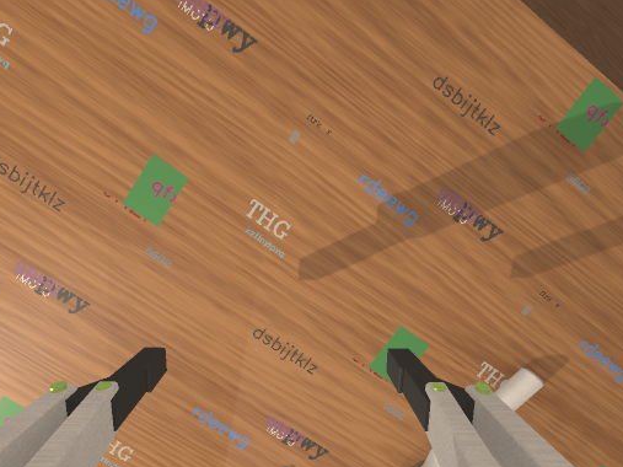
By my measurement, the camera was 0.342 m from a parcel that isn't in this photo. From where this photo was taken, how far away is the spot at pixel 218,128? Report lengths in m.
0.164 m.
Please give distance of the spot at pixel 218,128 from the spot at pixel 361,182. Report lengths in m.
0.082 m.
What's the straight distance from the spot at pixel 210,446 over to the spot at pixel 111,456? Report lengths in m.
0.061 m.
